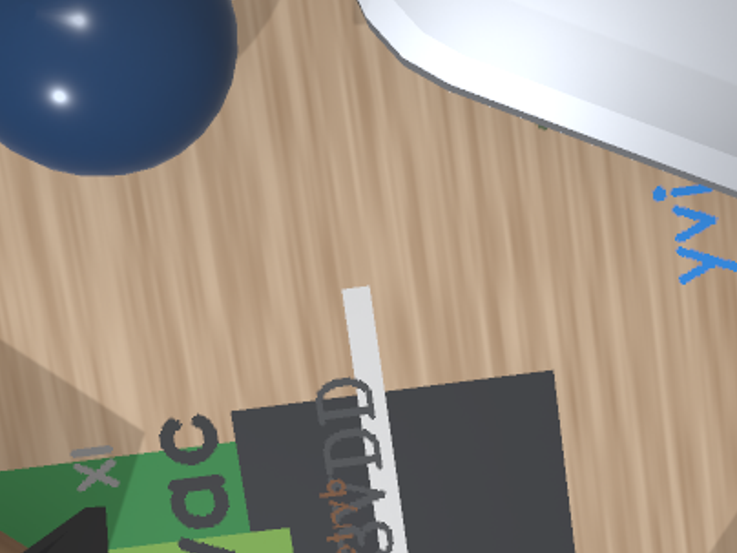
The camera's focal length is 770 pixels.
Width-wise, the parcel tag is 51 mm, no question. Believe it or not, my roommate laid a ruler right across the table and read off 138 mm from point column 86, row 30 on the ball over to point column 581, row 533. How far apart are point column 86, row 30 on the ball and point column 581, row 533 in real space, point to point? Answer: 138 mm
